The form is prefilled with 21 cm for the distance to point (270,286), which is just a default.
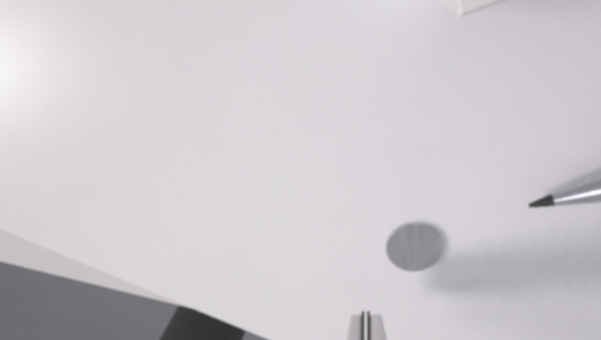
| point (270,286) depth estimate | 18.2 cm |
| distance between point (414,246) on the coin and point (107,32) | 11.8 cm |
